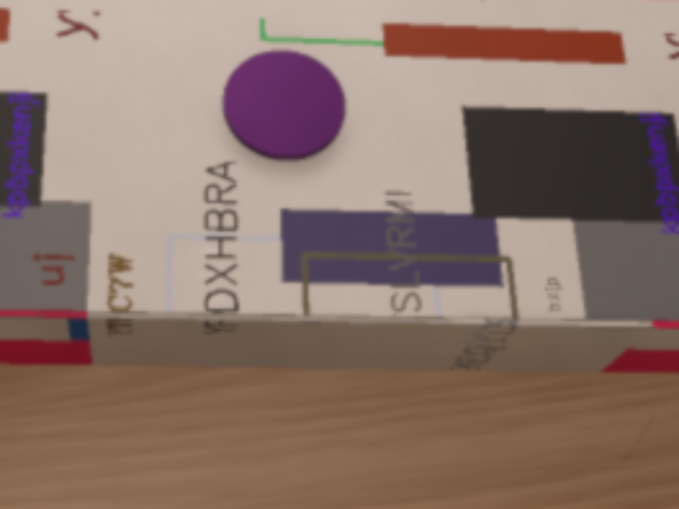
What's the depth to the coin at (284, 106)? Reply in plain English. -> The z-distance from the camera to the coin at (284, 106) is 0.238 m.
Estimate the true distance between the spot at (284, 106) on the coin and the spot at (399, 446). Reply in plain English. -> The direct distance between the spot at (284, 106) on the coin and the spot at (399, 446) works out to 0.074 m.
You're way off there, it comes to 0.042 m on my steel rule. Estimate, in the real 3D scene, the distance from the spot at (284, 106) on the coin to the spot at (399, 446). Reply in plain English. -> Going straight from the spot at (284, 106) on the coin to the spot at (399, 446) covers 0.042 m.
